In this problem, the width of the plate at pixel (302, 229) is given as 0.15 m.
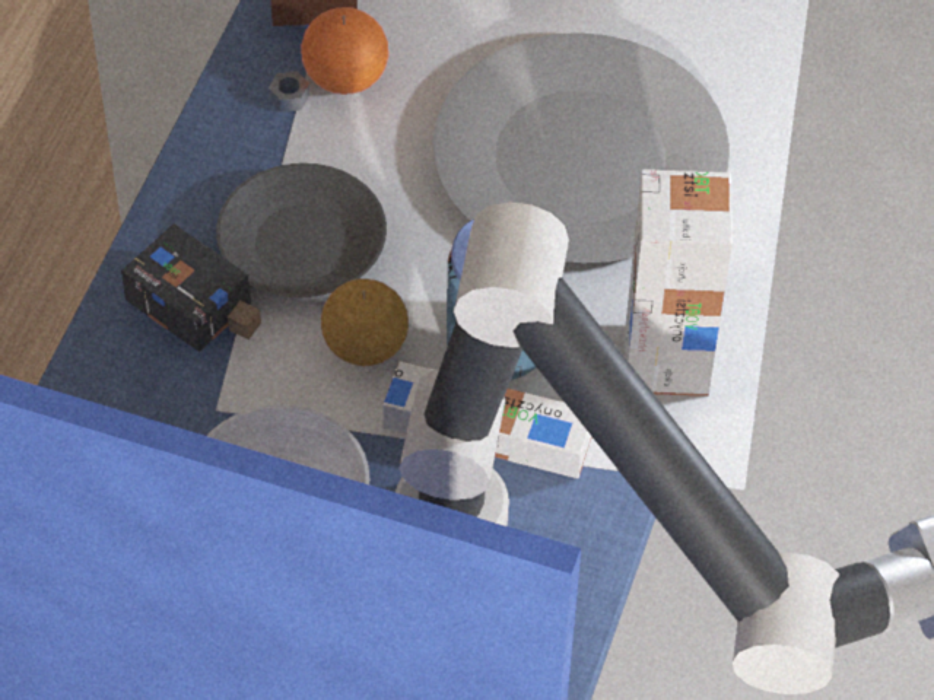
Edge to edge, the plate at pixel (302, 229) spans 0.15 m.
